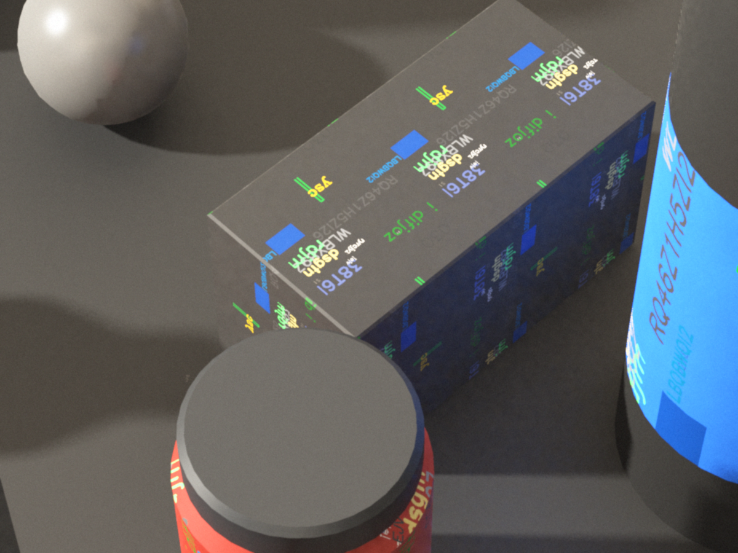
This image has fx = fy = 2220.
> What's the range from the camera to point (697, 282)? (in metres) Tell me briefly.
Its depth is about 0.57 meters.
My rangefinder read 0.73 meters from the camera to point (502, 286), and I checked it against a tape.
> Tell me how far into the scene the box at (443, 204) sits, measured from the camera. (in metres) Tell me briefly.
The depth is 0.7 meters.
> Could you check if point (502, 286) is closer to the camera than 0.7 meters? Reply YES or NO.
NO
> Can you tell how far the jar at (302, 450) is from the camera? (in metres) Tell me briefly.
That's 0.6 meters.
